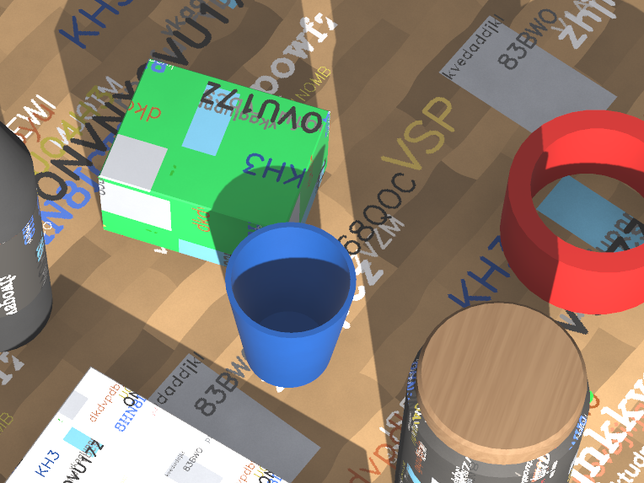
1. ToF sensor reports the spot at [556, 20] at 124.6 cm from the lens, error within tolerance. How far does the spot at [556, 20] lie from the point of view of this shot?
The depth is 124.6 cm.
